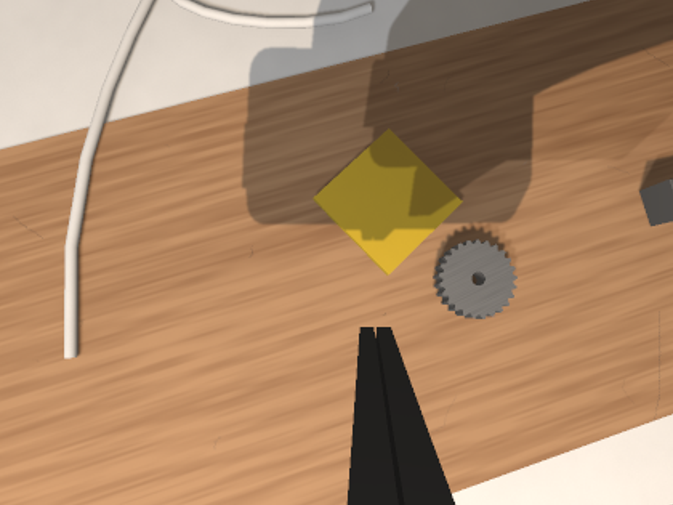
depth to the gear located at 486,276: 20.9 cm
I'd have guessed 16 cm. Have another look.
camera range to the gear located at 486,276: 20.9 cm
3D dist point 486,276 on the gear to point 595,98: 13.5 cm
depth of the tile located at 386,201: 22.2 cm
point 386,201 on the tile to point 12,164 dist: 20.7 cm
